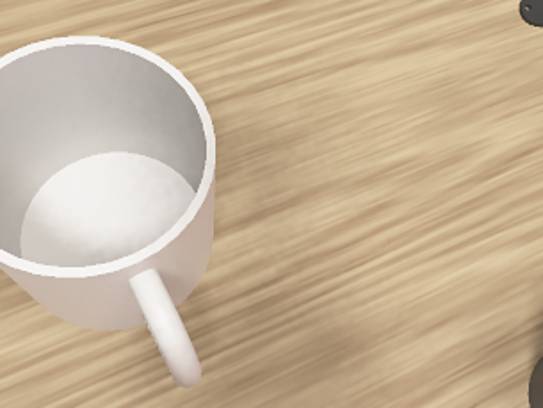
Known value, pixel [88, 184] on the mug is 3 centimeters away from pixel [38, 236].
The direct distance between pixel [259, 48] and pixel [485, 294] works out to 17 centimeters.
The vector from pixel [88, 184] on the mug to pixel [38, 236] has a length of 3 centimeters.
